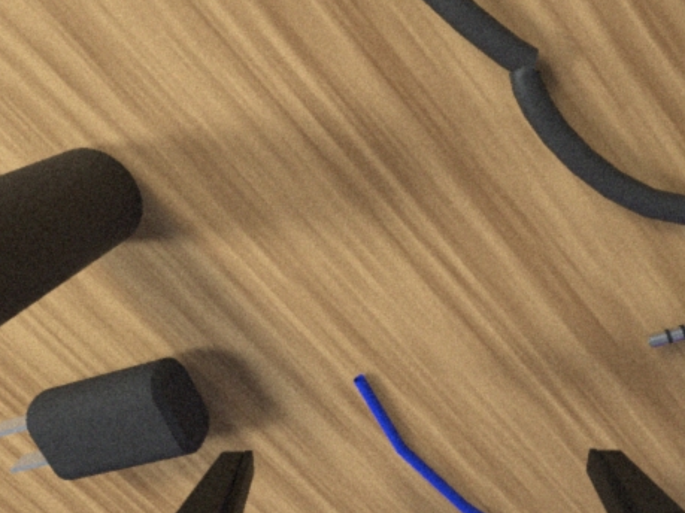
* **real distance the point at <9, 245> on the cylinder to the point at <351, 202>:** 3 inches
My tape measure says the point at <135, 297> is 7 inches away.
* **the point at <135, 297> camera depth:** 7 inches
